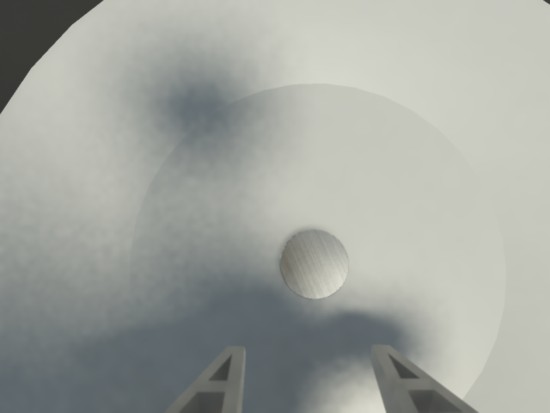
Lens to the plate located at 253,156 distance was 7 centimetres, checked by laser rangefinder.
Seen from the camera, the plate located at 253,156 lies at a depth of 7 centimetres.
